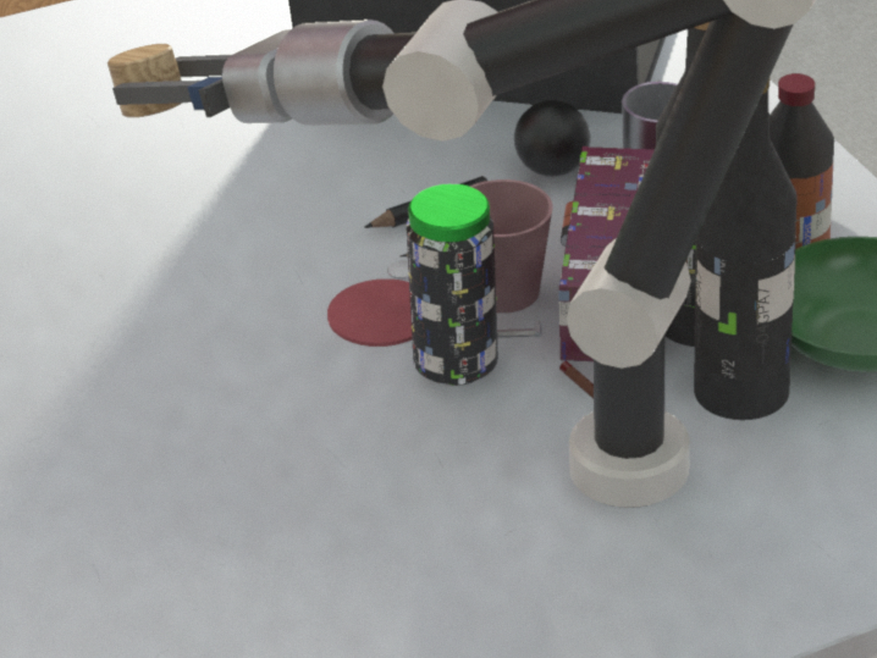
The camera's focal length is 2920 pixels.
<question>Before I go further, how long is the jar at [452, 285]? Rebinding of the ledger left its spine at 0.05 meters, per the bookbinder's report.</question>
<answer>Roughly 0.16 meters</answer>
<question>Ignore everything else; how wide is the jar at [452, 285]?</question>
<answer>Roughly 0.07 meters</answer>
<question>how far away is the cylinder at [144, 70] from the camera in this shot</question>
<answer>Roughly 2.13 meters</answer>
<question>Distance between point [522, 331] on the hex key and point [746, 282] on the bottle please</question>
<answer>Roughly 0.24 meters</answer>
